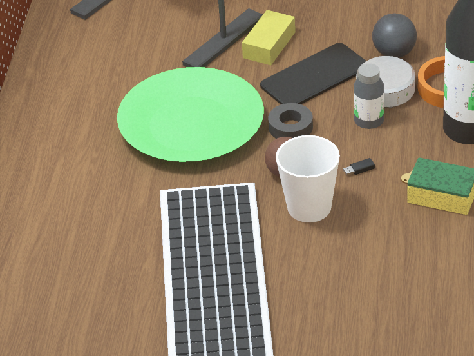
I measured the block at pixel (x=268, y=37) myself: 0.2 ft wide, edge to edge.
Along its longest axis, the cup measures 0.4 ft.
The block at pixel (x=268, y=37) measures 0.2 ft across.
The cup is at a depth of 8.9 ft.
